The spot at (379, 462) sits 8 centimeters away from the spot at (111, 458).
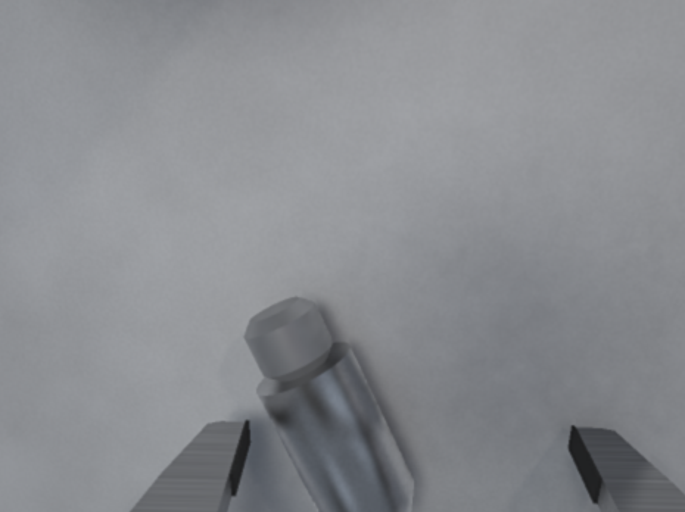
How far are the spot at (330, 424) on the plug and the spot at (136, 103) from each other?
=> In the real scene, the spot at (330, 424) on the plug and the spot at (136, 103) are separated by 8 centimeters, point to point.
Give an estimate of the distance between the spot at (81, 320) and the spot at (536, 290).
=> In the real scene, the spot at (81, 320) and the spot at (536, 290) are separated by 11 centimeters, point to point.
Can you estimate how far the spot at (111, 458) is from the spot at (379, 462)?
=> Going straight from the spot at (379, 462) to the spot at (111, 458) covers 8 centimeters.
